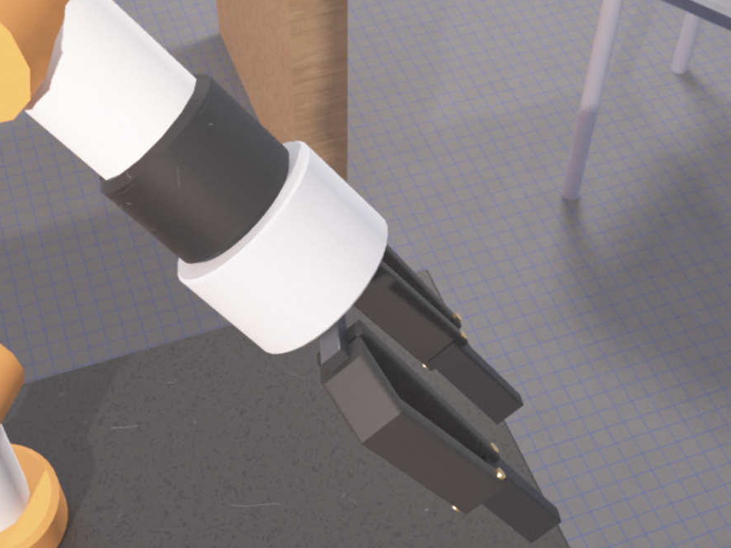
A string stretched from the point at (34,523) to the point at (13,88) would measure 39.8 cm.
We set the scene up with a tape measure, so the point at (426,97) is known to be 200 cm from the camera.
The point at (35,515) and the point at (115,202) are 35.2 cm apart.
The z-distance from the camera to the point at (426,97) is 200 cm.
